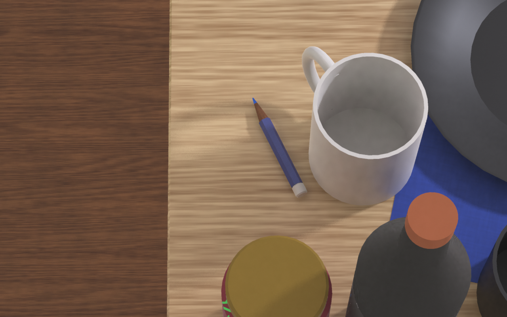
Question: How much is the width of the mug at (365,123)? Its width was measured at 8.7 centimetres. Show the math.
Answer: Real span ≈ 8.7 cm (given)
So the width is 8.7 cm.
